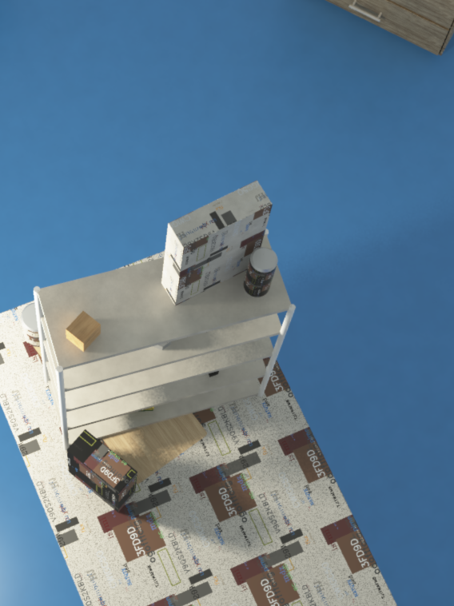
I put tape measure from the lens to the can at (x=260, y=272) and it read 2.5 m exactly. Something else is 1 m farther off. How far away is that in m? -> 3.5 m.
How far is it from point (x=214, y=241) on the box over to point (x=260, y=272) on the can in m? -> 0.14 m.
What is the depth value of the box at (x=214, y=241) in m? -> 2.4 m.
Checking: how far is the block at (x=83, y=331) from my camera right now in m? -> 2.51 m.
